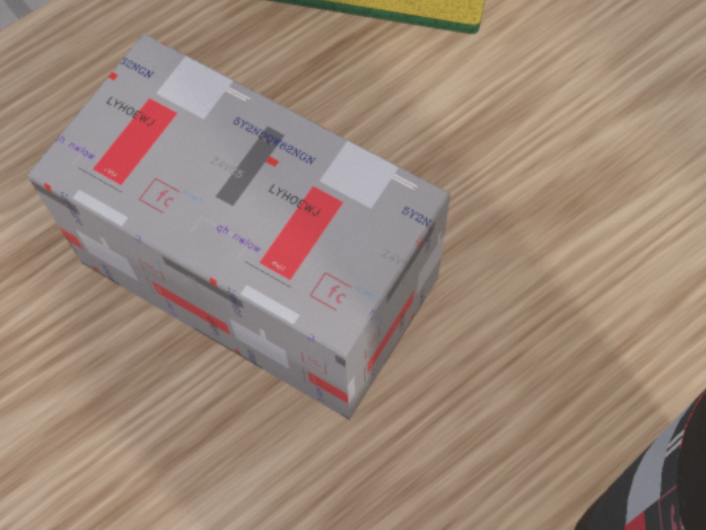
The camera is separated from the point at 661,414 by 387 mm.
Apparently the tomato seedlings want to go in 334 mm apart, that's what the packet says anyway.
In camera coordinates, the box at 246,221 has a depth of 341 mm.
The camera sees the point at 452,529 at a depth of 372 mm.
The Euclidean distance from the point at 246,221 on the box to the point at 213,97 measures 49 mm.
